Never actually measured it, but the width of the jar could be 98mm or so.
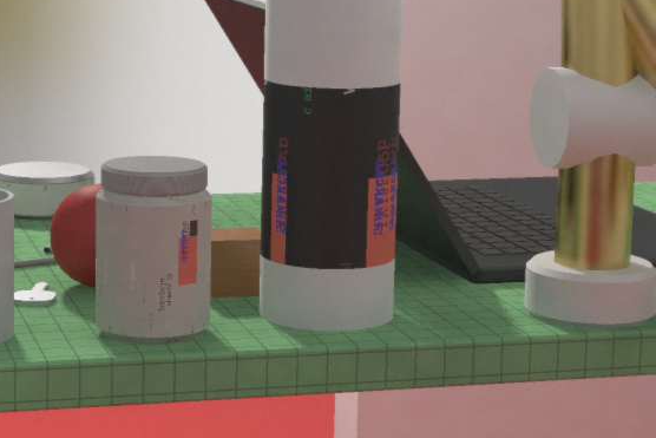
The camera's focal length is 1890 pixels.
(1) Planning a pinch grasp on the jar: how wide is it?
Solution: 70mm
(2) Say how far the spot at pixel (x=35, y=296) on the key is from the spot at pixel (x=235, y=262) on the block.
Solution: 136mm
